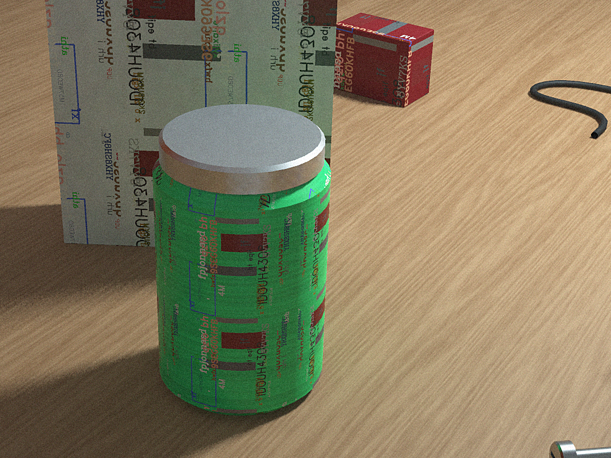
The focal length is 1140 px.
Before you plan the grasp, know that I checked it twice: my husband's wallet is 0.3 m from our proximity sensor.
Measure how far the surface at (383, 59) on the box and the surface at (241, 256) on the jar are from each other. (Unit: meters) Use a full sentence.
Going straight from the surface at (383, 59) on the box to the surface at (241, 256) on the jar covers 0.47 m.

